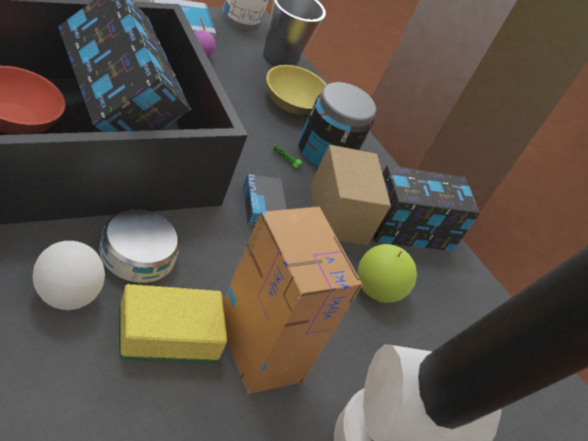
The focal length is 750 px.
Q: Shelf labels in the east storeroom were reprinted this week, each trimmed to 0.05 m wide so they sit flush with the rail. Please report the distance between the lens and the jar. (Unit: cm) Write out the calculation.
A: Real size ≈ 12.1 cm
Edge pixels: (317, 166), (356, 88)
Apparent size = sqrt((356 - 317)^2 + (166 - 88)^2) = 87 px
Depth = focal length * real size / apparent size = 750 * 12.1 / 87 = 104.3 cm
